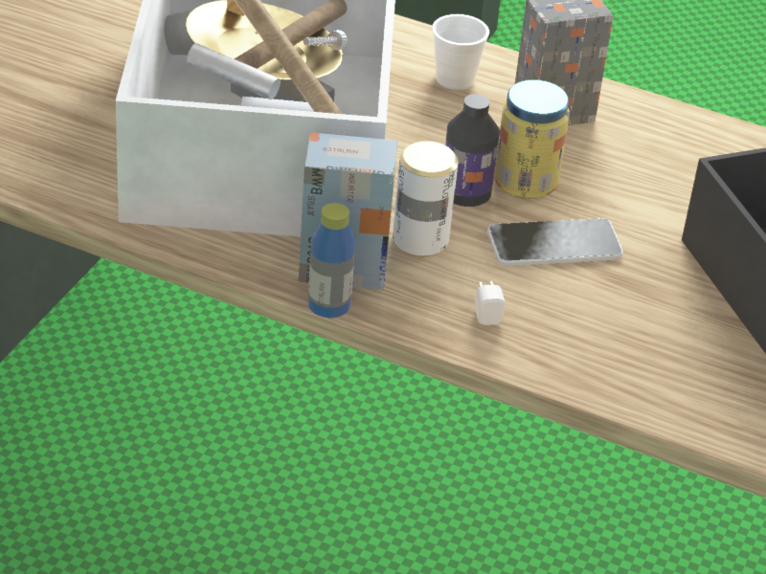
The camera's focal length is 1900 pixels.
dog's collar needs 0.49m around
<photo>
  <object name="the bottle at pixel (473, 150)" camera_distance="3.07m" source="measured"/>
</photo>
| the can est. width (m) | 0.09 |
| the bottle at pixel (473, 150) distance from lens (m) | 3.07 |
